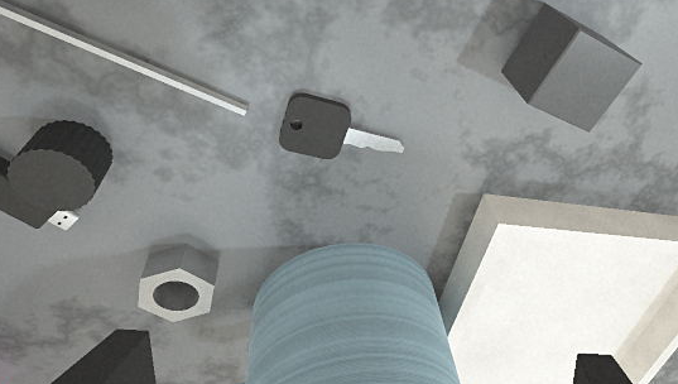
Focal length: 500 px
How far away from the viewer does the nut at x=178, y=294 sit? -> 0.214 meters.
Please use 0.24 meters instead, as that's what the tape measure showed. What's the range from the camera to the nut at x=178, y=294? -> 0.24 meters.
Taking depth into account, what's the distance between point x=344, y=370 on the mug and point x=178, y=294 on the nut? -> 0.094 meters.
